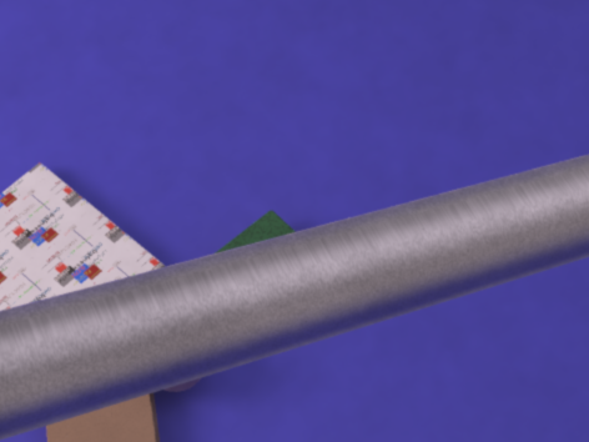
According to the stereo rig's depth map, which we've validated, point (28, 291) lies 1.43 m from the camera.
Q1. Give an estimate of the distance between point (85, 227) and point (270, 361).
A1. I get 0.27 m.

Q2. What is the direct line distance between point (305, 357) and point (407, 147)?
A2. 0.29 m

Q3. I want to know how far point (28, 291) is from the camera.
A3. 1.43 m, going by the figure you gave.

